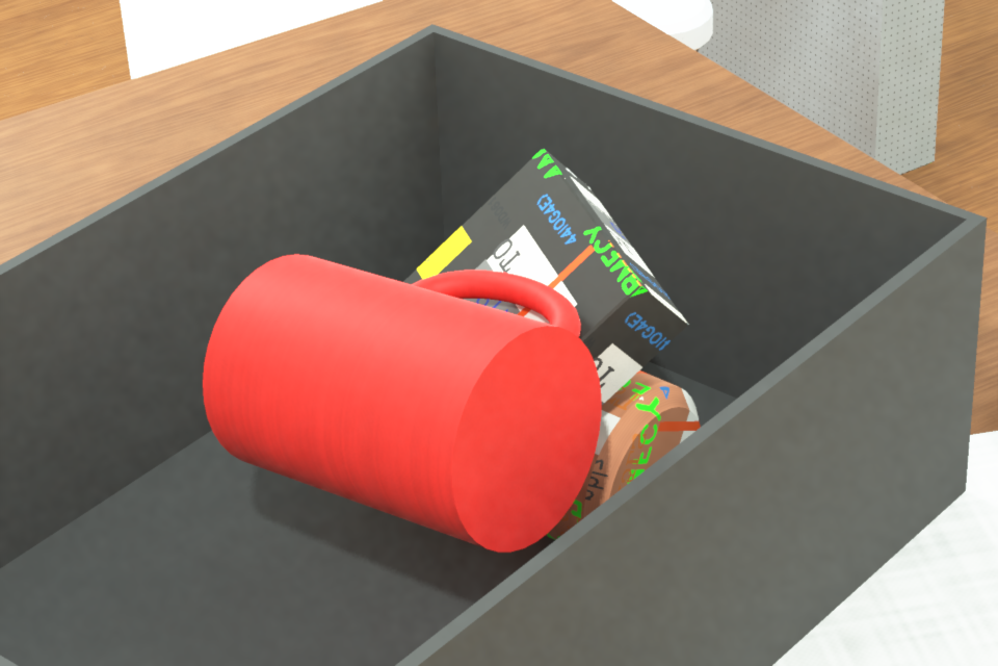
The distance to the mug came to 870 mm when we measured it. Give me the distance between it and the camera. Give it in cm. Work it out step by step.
Distance = 87.0 cm, as given
Answer: 87.0 cm
